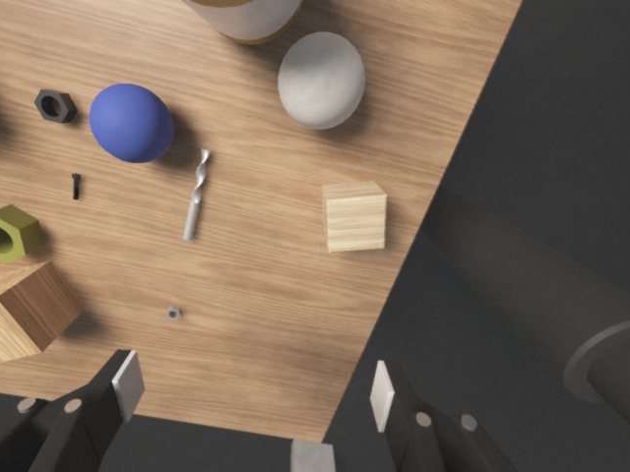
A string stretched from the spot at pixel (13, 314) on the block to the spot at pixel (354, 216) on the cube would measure 215 mm.
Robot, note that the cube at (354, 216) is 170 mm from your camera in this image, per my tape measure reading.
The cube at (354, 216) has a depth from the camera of 170 mm.
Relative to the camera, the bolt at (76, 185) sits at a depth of 179 mm.
